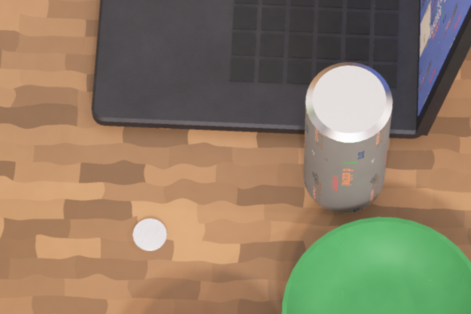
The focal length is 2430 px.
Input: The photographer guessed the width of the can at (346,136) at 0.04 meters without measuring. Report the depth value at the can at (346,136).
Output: around 1.47 meters
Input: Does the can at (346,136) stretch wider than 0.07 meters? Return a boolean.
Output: false
